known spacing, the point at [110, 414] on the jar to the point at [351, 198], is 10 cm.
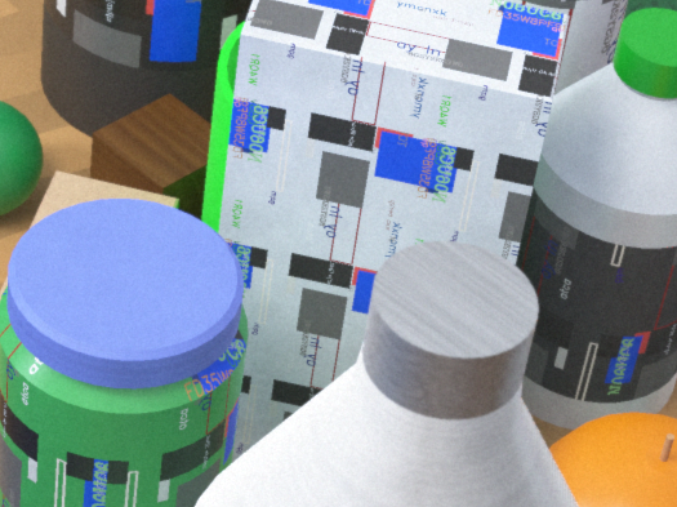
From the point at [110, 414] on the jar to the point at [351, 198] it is 10 cm.
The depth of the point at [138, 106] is 87.1 cm.
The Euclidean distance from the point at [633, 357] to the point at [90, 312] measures 21.5 cm.
